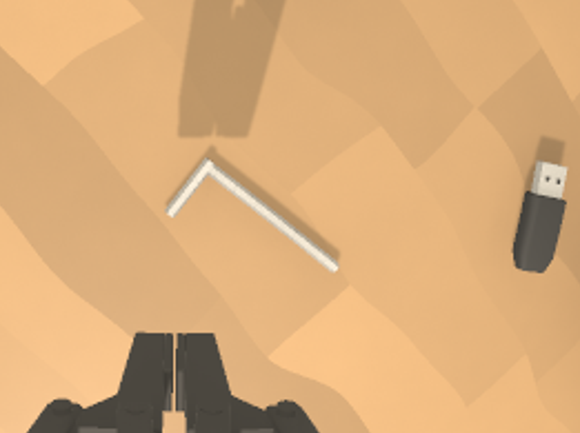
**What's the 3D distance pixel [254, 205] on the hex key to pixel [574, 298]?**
142 millimetres.

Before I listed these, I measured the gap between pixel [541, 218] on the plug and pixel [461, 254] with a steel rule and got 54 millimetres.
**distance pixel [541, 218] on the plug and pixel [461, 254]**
54 millimetres.

